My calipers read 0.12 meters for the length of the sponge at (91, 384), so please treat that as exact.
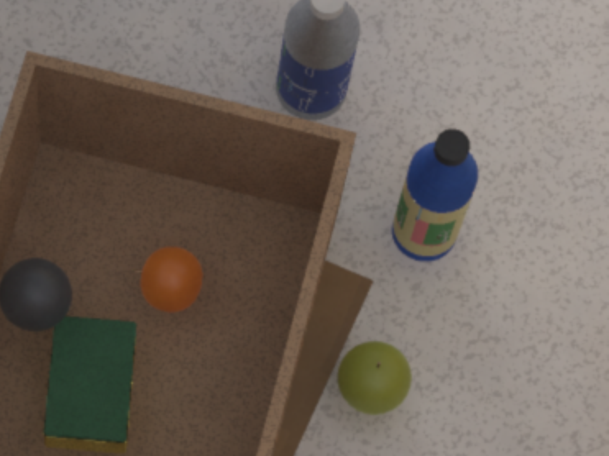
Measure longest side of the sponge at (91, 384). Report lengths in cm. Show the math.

Real size ≈ 12.0 cm (your figure)
So the length is 12.0 cm.
